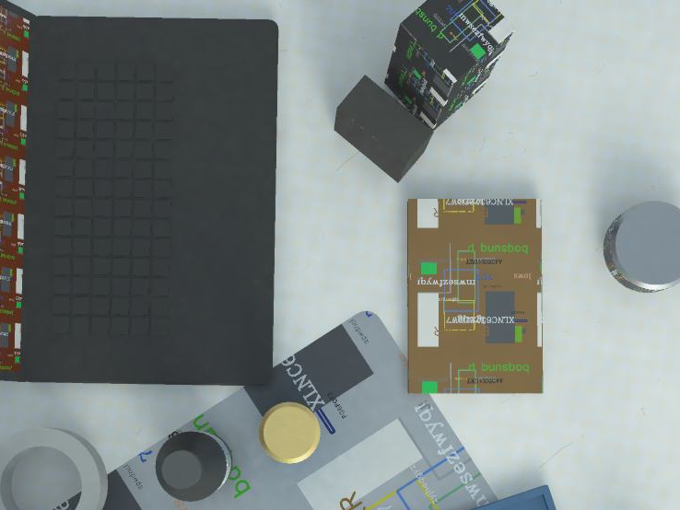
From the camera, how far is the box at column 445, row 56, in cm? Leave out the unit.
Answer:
105.1
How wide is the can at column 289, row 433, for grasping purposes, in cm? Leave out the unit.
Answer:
5.2
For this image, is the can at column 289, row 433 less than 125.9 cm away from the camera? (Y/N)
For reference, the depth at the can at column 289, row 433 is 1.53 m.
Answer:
N
